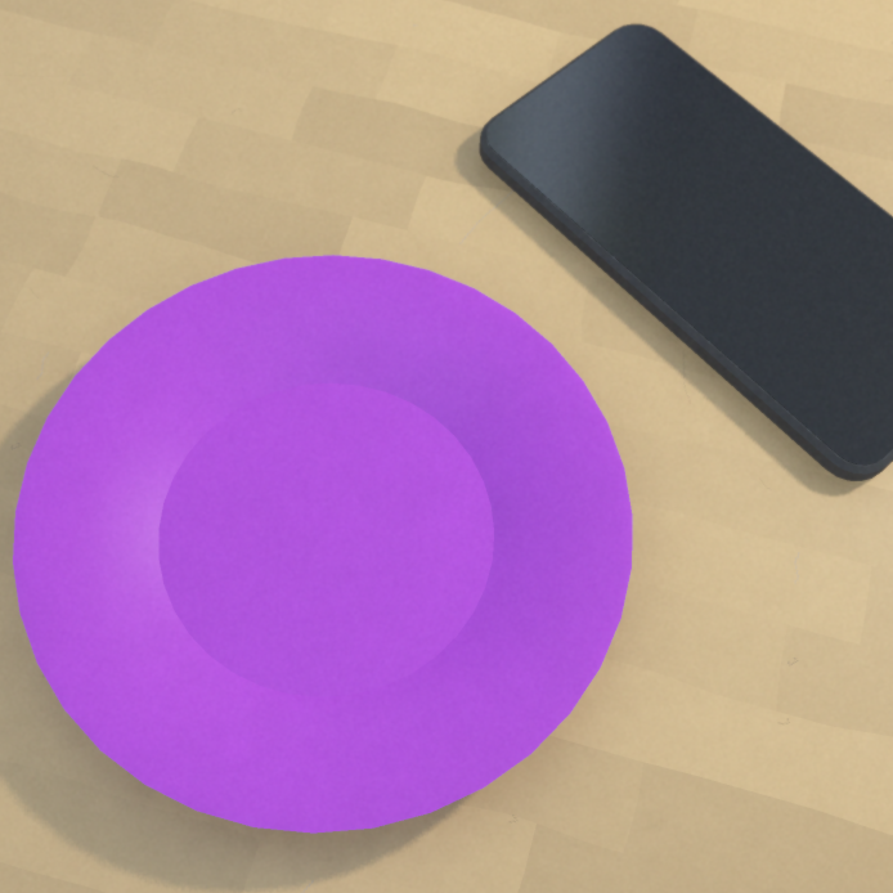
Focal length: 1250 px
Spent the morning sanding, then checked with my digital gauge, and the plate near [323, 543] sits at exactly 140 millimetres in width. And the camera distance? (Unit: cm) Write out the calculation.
Actual size ≈ 14.0 cm (as stated)
Opposite edges: (14, 543), (631, 543)
Size in the image = 631 - 14 = 617 px
Depth = focal length * actual size / size in the image = 1250 * 14.0 / 617 = 28.4 cm
